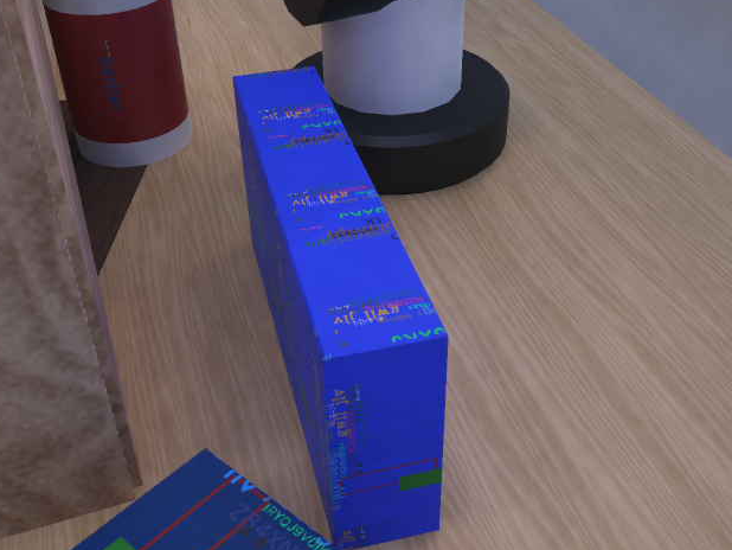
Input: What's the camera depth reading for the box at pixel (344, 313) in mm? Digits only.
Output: 262
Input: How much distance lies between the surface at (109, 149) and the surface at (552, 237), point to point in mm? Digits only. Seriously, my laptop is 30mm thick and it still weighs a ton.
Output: 246
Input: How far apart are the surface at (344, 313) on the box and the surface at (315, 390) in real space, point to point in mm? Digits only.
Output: 31
